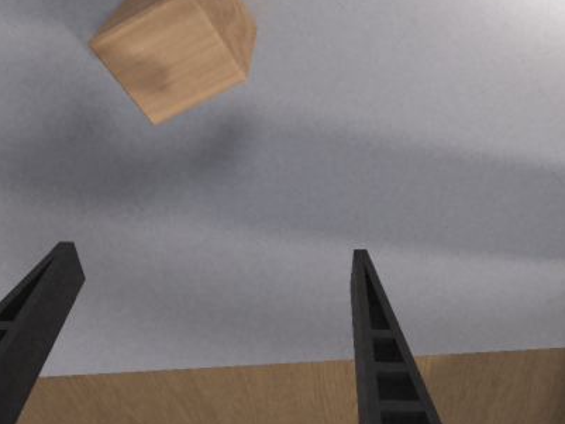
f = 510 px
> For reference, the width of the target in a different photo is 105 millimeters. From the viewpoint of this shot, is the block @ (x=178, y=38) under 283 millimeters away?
Yes.
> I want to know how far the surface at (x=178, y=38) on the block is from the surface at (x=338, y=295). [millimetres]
About 237 millimeters.
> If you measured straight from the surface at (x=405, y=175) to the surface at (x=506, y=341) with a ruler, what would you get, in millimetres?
About 198 millimeters.
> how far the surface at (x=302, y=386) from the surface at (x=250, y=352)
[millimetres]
About 1288 millimeters.
